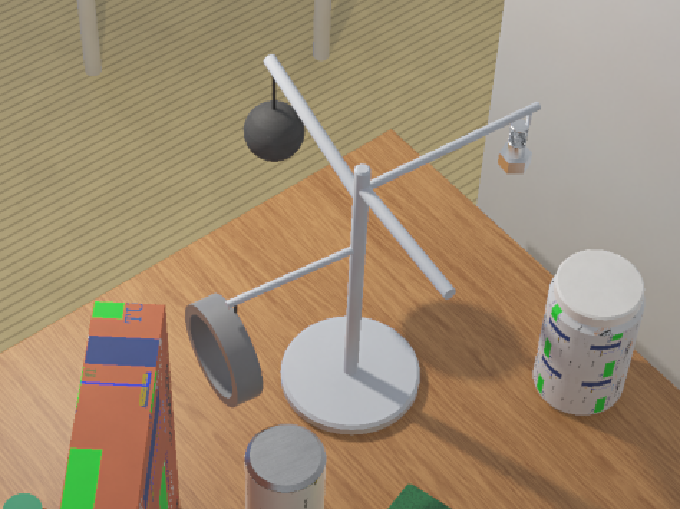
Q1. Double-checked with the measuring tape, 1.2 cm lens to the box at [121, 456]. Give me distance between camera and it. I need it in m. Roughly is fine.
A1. About 1.2 meters, going by the photo. Is 1.2 cm a typo?

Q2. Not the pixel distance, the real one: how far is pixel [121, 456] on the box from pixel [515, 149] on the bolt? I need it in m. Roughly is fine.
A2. ~0.5 meters.

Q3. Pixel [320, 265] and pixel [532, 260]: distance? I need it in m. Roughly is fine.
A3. ~0.3 meters.

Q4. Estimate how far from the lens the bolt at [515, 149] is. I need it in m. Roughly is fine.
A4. ~1.5 meters.

